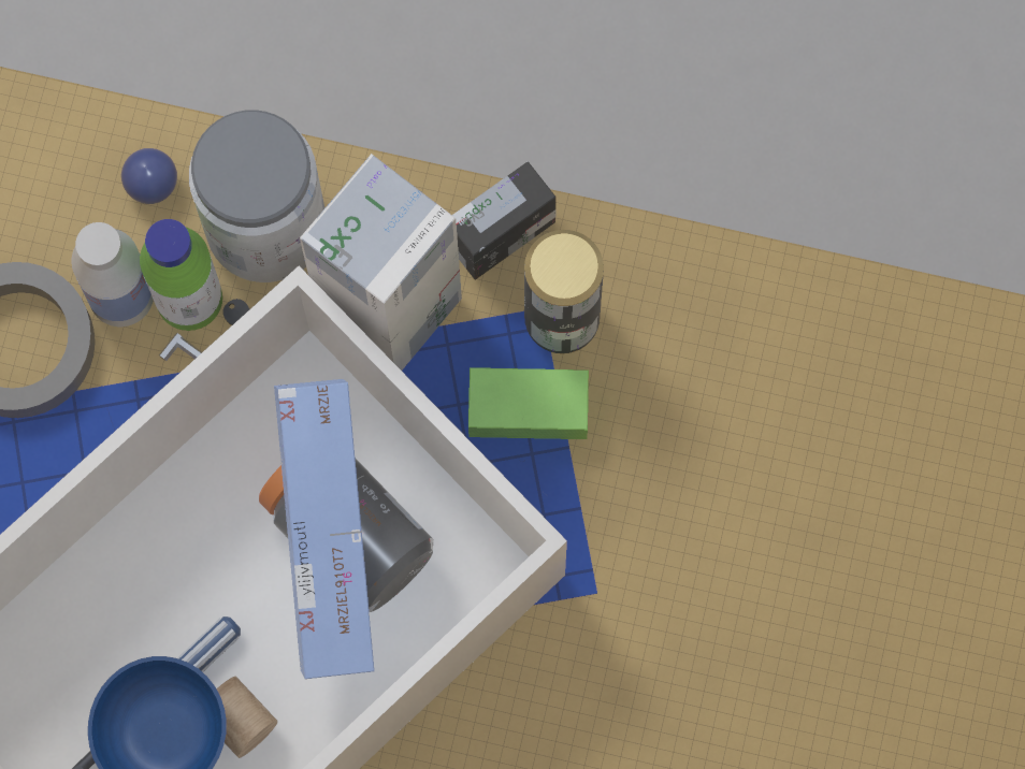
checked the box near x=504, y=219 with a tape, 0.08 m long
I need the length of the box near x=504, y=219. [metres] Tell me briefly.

0.08 m end to end.

